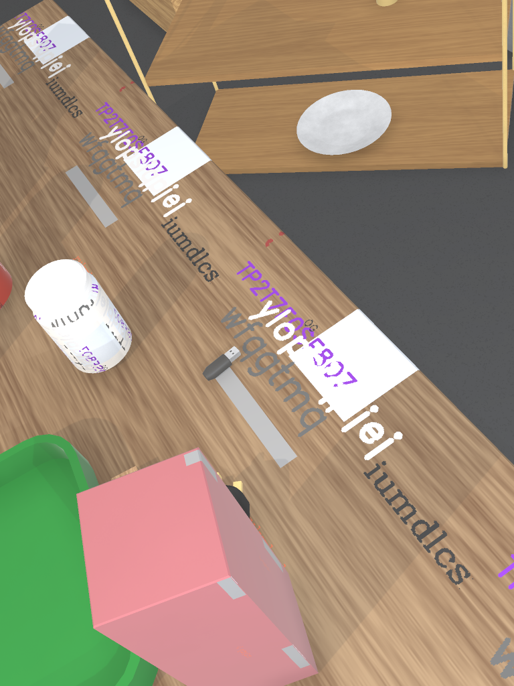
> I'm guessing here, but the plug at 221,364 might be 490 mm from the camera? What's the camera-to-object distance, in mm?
656 mm
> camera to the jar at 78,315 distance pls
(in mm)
635 mm
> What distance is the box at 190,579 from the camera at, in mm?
348 mm
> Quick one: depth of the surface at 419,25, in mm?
1521 mm
